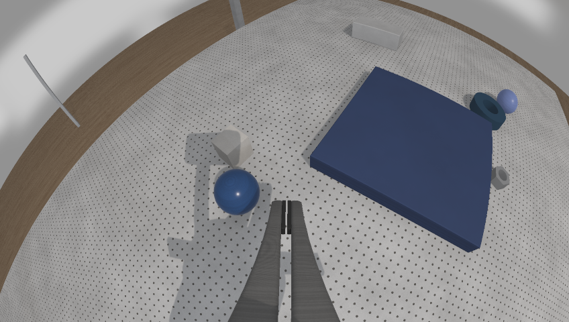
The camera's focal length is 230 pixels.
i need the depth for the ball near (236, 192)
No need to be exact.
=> The ball near (236, 192) sits 18 centimeters from the camera.
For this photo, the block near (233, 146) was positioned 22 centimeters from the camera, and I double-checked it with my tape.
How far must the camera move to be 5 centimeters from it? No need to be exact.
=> That comes to 17 centimeters.
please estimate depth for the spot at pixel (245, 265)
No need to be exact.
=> The distance between the lens and the spot at pixel (245, 265) is 18 centimeters.
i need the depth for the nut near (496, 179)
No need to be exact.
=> Relative to the camera, the nut near (496, 179) sits at a depth of 18 centimeters.
